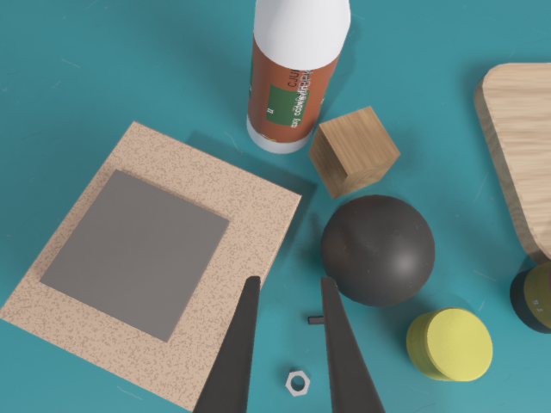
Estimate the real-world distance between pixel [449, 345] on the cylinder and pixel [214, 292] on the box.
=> around 14.3 centimetres
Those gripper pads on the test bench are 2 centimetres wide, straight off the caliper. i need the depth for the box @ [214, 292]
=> around 18.5 centimetres
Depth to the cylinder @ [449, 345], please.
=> around 23.6 centimetres
